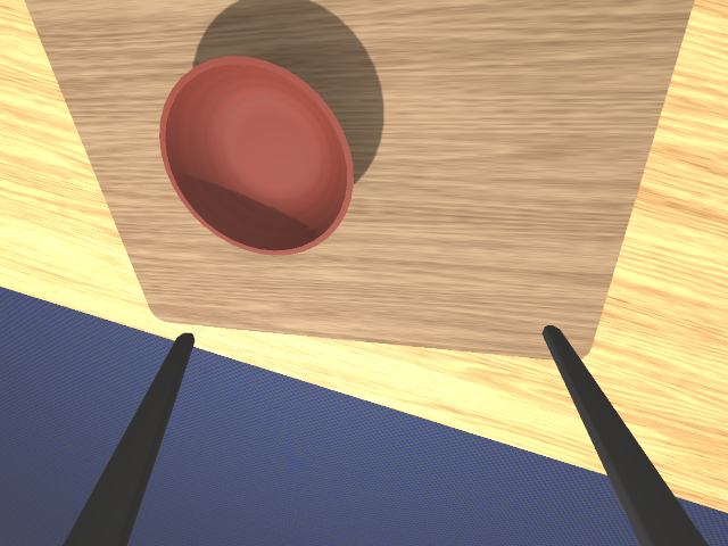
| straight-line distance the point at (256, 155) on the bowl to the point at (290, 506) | 191.7 centimeters |
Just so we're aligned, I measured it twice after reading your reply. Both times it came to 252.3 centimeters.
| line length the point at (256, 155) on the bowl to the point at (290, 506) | 252.3 centimeters |
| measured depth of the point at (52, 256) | 40.7 centimeters |
